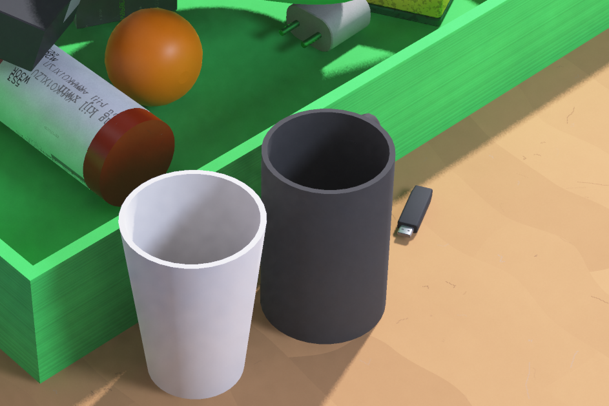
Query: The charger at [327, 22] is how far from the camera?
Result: ~47.9 in
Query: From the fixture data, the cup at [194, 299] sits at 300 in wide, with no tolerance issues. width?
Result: About 2.6 in, going by the photo. Is 300 in a typo?
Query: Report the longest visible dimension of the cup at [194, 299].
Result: ~4.7 in
